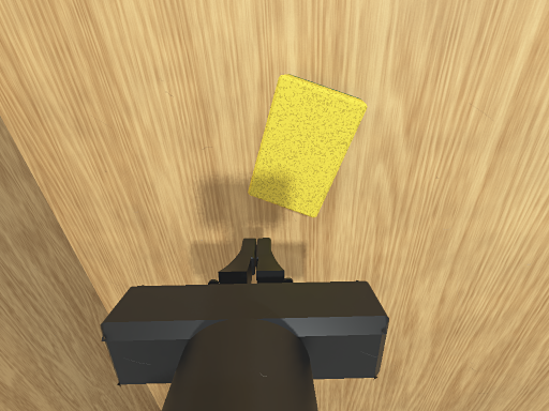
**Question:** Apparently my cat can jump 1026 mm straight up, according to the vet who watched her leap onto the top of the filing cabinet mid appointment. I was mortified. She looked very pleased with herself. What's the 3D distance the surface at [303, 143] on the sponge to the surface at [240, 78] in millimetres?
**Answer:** around 76 mm

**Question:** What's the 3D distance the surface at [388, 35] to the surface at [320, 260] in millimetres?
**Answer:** around 204 mm

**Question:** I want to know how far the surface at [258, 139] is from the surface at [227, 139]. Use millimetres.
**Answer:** around 29 mm

